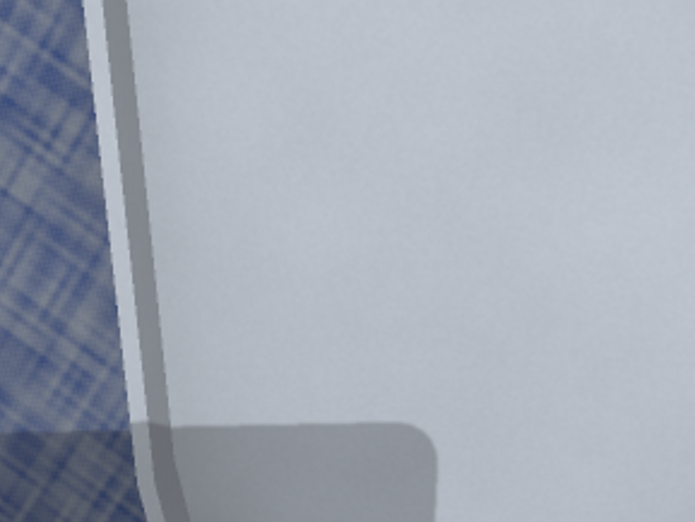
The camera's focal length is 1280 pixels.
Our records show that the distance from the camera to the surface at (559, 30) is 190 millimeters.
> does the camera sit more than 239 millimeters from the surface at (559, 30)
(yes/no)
no
